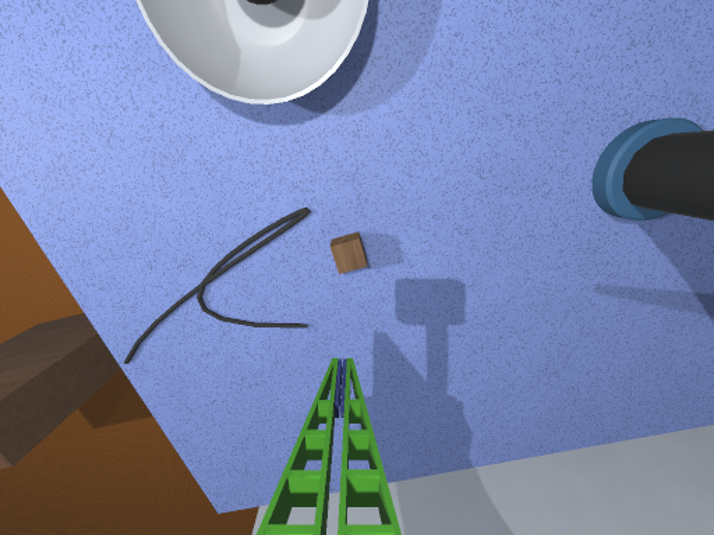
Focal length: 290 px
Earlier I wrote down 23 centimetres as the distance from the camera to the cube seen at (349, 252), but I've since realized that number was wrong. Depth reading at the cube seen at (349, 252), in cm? 28 centimetres.
